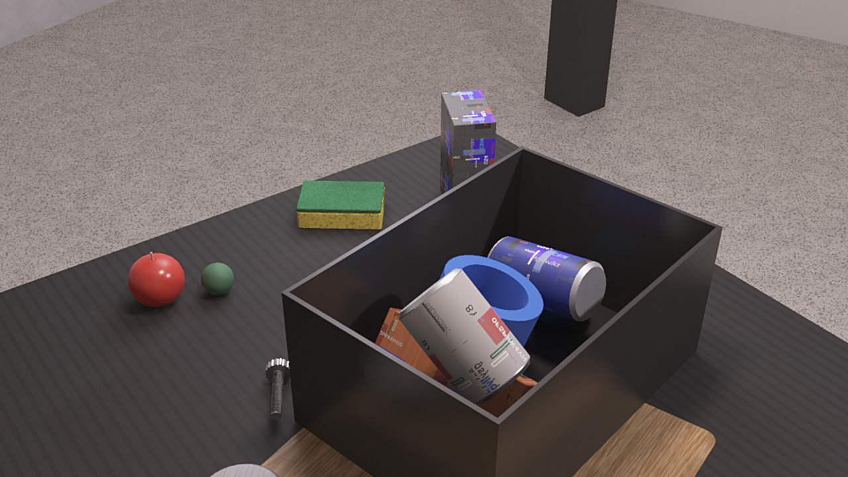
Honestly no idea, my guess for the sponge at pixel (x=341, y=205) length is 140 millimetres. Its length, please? ~116 millimetres.
